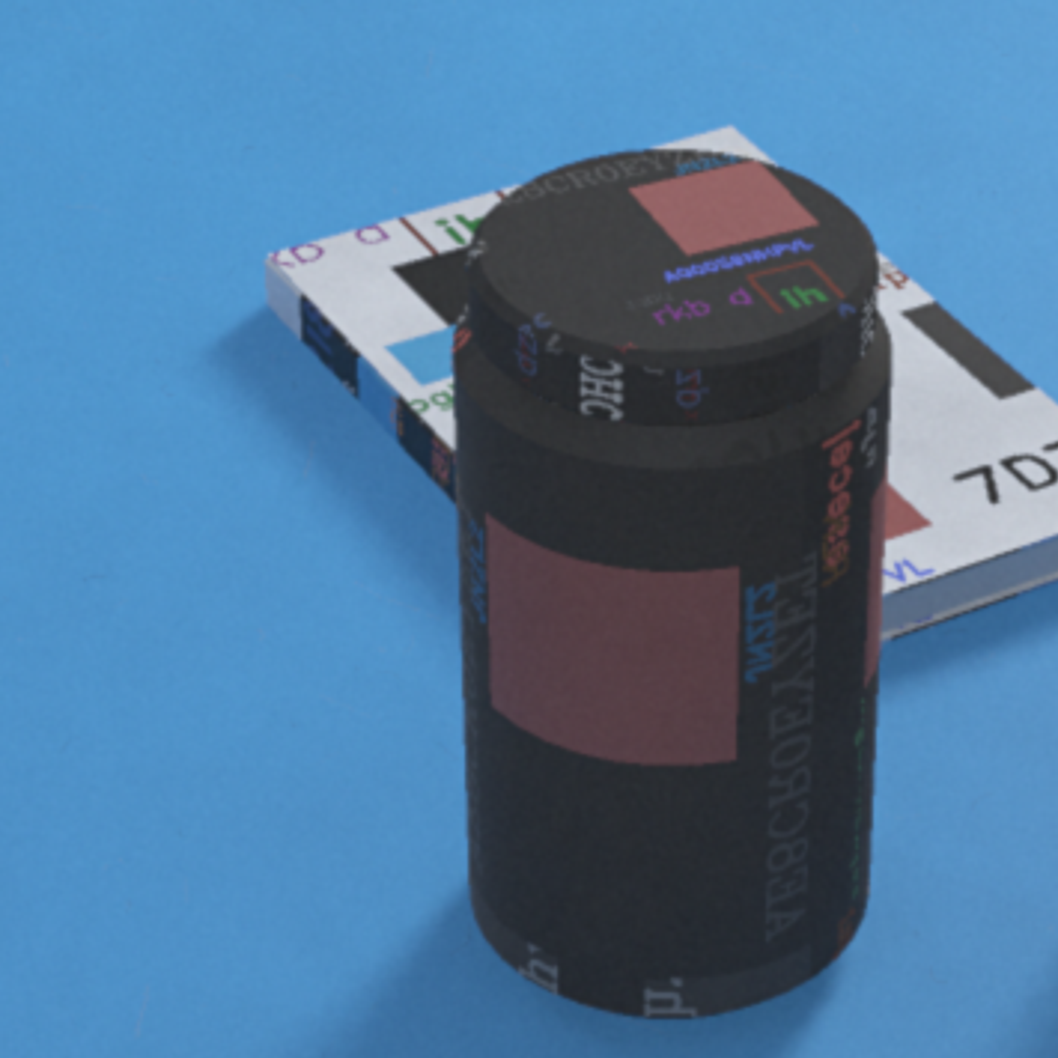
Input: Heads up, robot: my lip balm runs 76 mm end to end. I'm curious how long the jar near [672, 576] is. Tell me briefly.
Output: That's around 158 mm.
